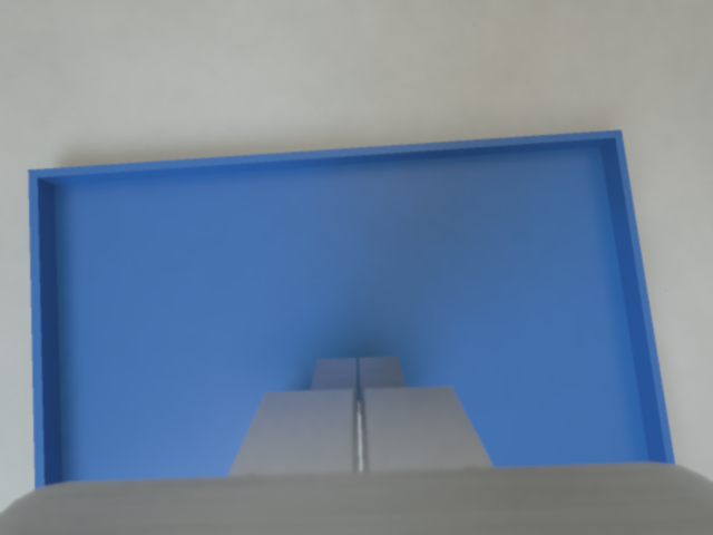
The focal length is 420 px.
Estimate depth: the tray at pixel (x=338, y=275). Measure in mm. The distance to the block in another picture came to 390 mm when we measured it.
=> 184 mm
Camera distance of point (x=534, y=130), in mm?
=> 200 mm
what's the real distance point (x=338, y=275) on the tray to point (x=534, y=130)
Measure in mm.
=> 117 mm
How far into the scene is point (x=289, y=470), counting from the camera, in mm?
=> 74 mm
